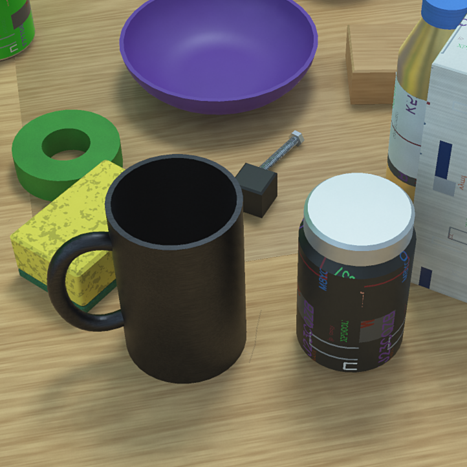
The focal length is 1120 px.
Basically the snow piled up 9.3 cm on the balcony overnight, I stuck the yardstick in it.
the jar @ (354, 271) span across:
6 cm
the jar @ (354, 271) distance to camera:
57.2 cm
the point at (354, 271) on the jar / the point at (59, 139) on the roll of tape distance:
27.6 cm
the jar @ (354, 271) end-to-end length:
11.3 cm
